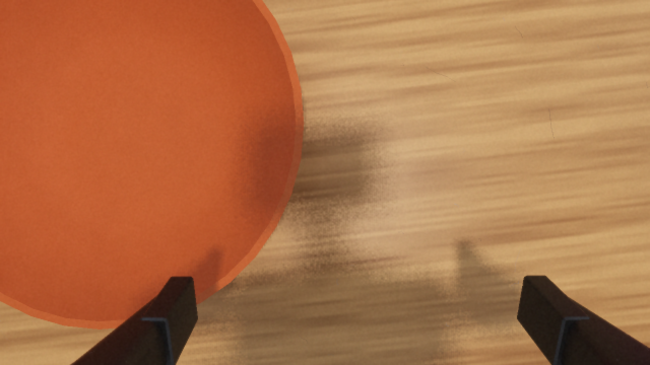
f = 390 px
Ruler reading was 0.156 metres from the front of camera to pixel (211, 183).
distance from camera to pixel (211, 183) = 0.156 metres
